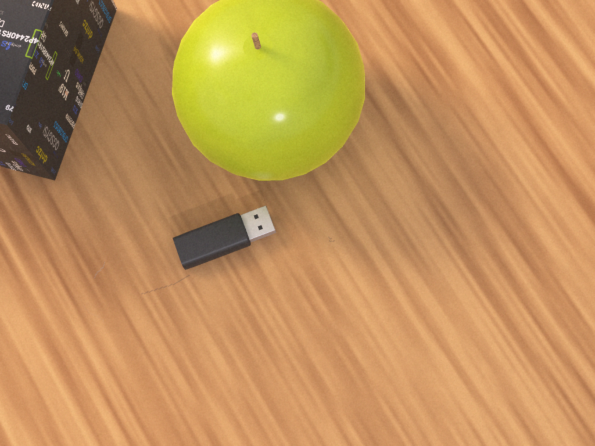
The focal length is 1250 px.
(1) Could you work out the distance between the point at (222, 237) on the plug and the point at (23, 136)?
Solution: 93 mm.
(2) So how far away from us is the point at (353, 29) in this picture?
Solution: 569 mm.
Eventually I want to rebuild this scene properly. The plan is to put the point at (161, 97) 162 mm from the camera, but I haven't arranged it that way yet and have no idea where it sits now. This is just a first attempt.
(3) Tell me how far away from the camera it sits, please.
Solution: 568 mm.
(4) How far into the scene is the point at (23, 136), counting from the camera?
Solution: 514 mm.
